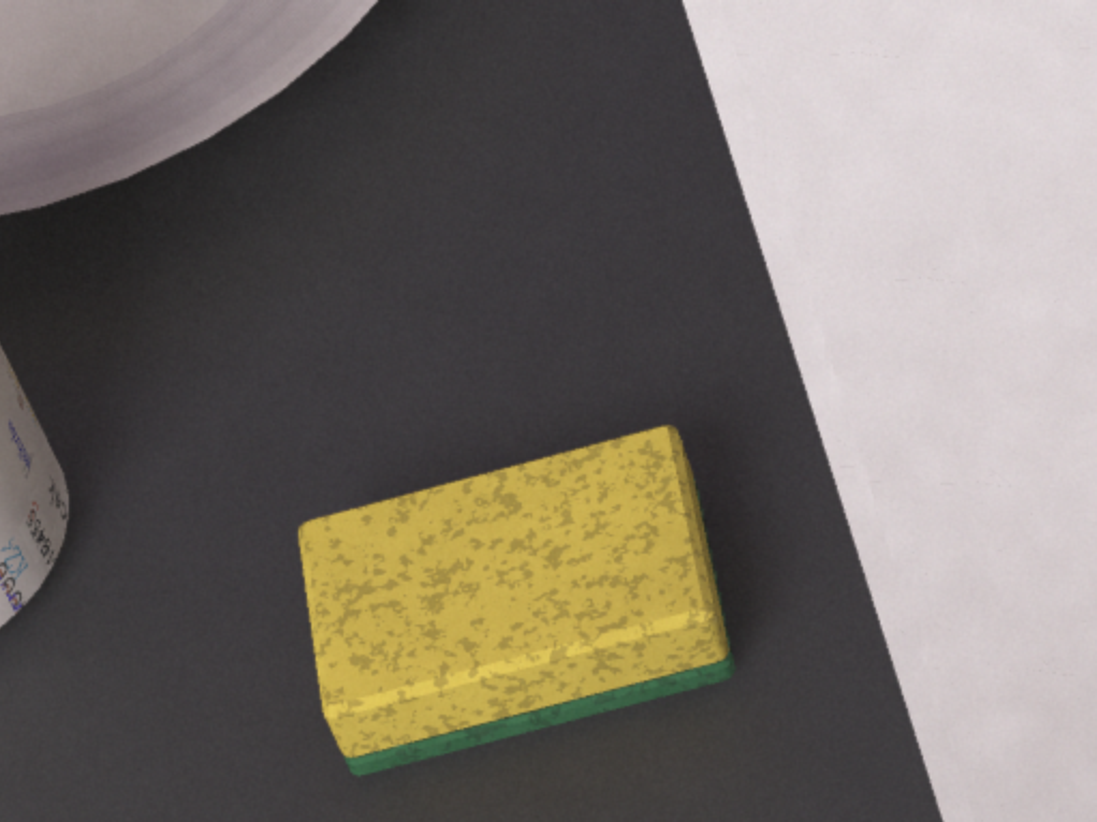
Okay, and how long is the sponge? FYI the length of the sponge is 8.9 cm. 8.9 cm.
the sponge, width 6 cm.
